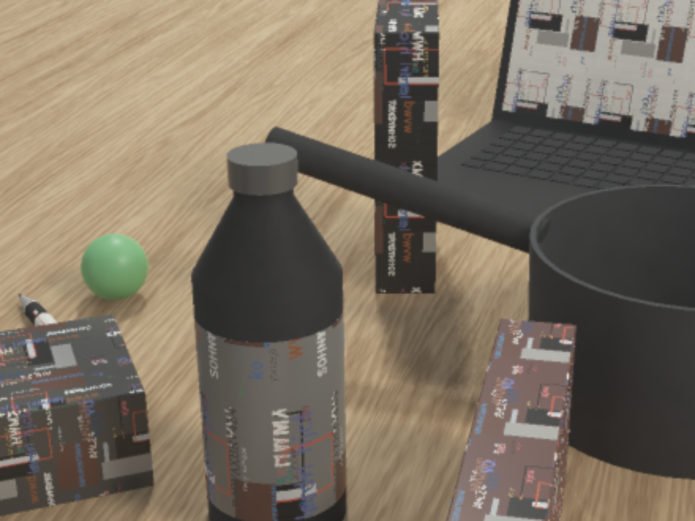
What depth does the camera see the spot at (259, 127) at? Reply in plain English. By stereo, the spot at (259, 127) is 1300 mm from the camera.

1300 mm, going by the figure you gave.

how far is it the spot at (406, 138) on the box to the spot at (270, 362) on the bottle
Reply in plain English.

315 mm

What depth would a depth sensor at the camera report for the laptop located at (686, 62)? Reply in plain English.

It's 1177 mm away.

